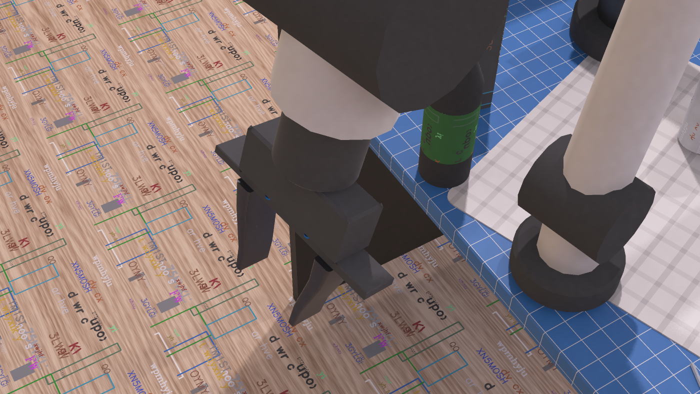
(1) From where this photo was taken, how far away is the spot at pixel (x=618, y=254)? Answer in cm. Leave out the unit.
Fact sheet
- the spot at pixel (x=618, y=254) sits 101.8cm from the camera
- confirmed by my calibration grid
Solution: 101.8
